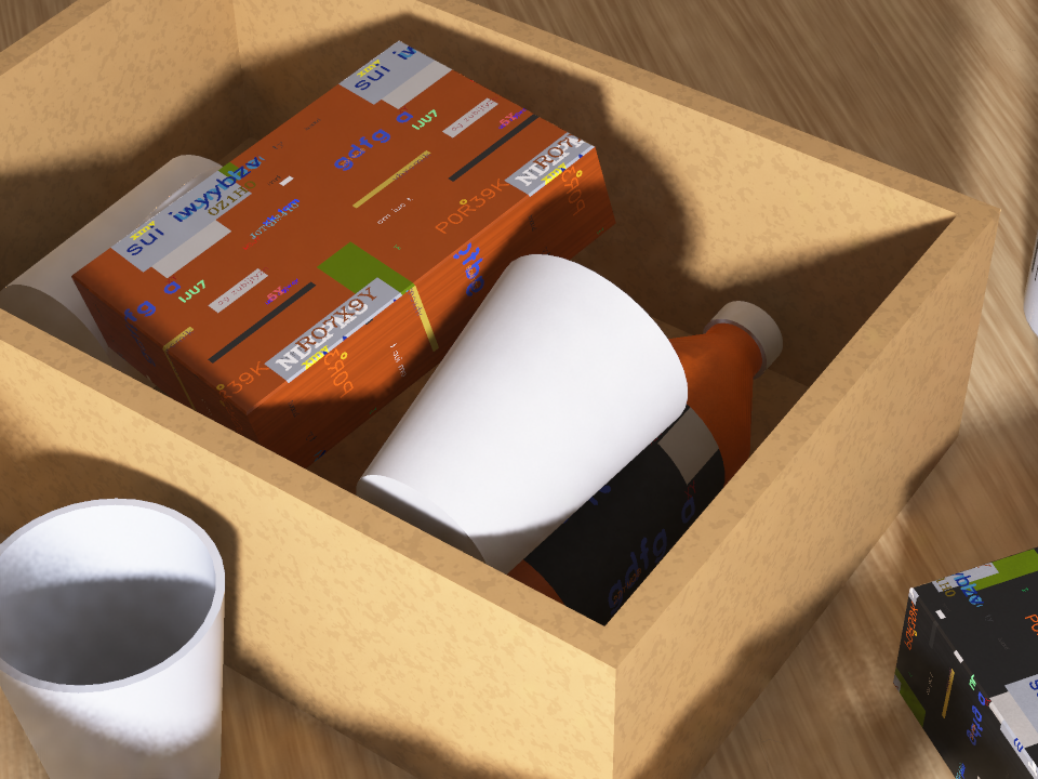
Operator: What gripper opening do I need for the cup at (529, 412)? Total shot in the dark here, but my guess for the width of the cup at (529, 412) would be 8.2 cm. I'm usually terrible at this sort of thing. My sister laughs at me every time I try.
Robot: 6.9 cm
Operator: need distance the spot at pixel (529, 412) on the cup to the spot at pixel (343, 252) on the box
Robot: 12.1 cm
